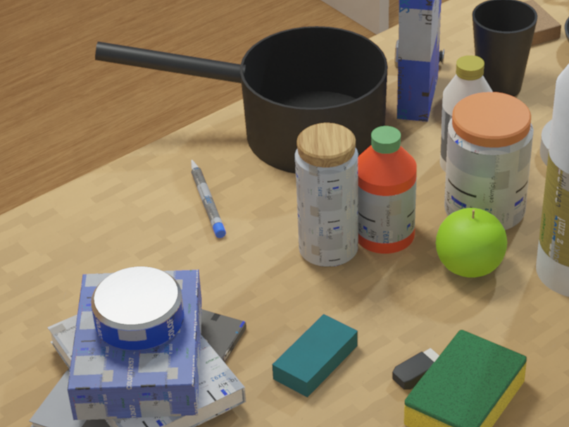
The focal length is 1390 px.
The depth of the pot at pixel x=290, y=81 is 5.6 feet.
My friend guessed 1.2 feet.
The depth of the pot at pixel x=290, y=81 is 5.6 feet.
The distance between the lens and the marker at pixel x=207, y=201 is 5.1 feet.
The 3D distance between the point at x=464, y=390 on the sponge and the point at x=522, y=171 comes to 0.9 feet.
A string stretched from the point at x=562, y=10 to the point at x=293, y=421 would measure 2.6 feet.
